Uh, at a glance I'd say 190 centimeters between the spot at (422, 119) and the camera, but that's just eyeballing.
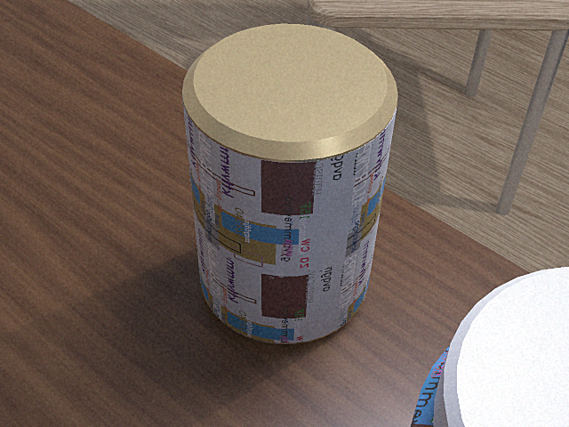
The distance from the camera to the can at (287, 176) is 24.4 centimeters.
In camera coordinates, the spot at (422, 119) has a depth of 173.8 centimeters.
